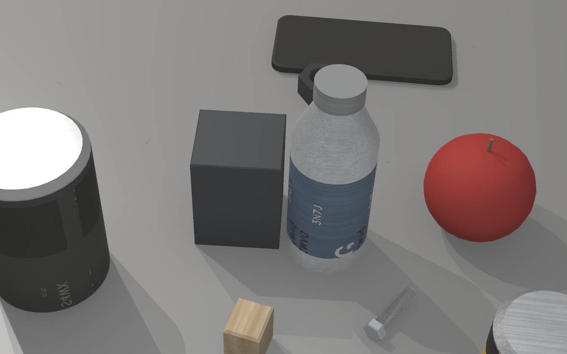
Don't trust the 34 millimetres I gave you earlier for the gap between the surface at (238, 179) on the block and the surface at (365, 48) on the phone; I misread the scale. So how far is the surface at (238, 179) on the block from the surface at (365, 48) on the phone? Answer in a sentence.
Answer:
The straight-line distance between the surface at (238, 179) on the block and the surface at (365, 48) on the phone is 235 millimetres.
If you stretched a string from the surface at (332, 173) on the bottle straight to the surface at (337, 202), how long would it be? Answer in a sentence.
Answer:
The vector from the surface at (332, 173) on the bottle to the surface at (337, 202) has a length of 25 millimetres.
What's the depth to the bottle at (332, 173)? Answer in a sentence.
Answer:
The distance between the lens and the bottle at (332, 173) is 528 millimetres.
